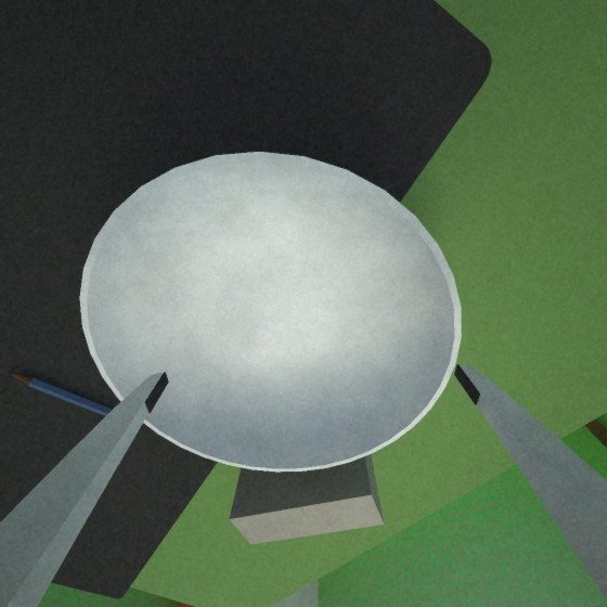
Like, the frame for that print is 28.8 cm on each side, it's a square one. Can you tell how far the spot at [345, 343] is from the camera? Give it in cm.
about 19.3 cm

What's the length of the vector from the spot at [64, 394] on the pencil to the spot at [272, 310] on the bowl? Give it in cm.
about 17.9 cm

